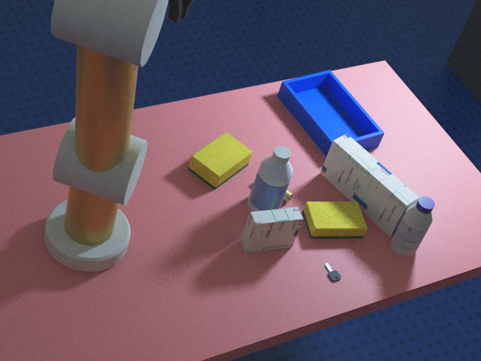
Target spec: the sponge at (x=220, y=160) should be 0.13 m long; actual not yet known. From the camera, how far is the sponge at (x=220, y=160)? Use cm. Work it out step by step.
Real size ≈ 10.9 cm
Endpoints: (197, 177), (242, 143)
Size in pixels = √((242 − 197)² + (177 − 143)²) = 56 px
Focal length ≈ 1020 px
Distance from the camera = focal length × real size / size in pixels = 1020 × 10.9 / 56 = 198.5 cm
